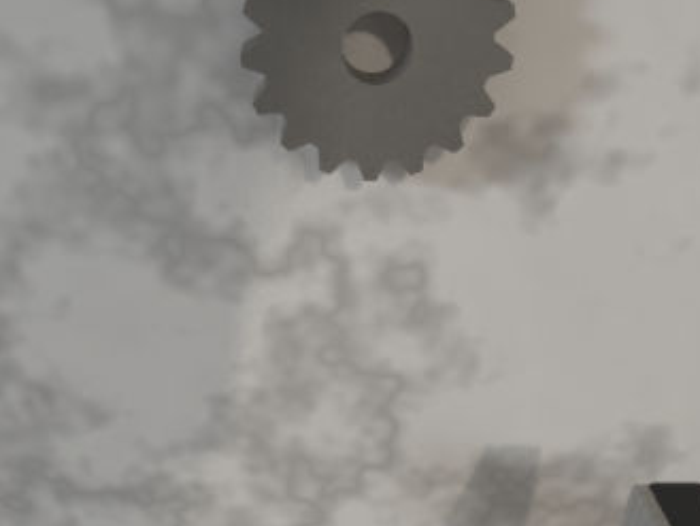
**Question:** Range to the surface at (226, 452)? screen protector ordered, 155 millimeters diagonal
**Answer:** 160 millimeters

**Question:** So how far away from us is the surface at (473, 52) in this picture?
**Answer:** 123 millimeters

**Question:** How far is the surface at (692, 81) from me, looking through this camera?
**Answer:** 135 millimeters

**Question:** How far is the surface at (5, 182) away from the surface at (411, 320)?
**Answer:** 73 millimeters

